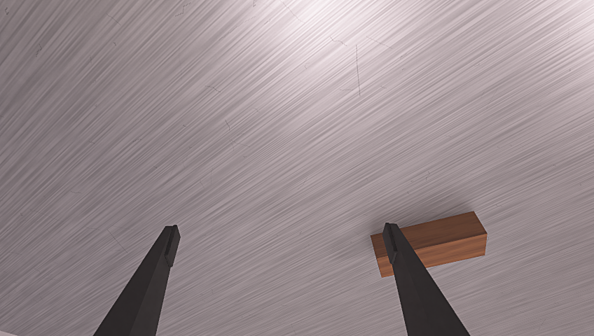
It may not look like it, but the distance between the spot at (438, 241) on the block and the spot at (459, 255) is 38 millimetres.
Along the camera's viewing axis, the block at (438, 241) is 372 millimetres out.
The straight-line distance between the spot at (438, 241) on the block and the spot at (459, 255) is 38 millimetres.
